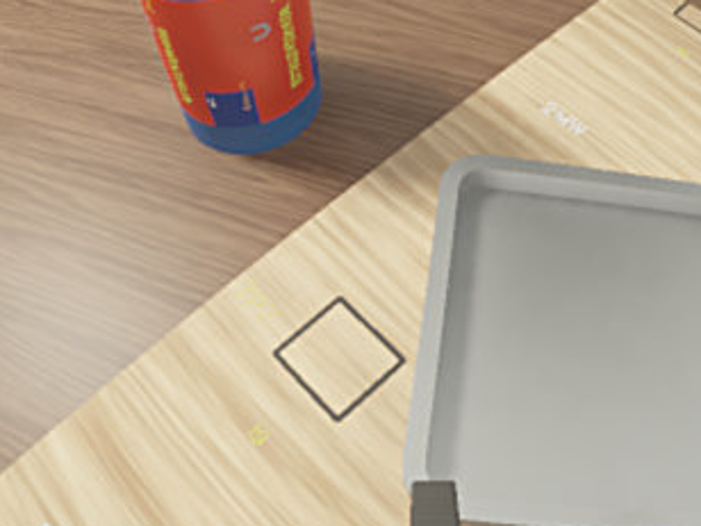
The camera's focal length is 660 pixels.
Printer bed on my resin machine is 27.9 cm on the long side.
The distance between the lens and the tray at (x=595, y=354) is 18.1 cm.
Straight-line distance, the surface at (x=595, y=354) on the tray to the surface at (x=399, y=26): 15 cm.
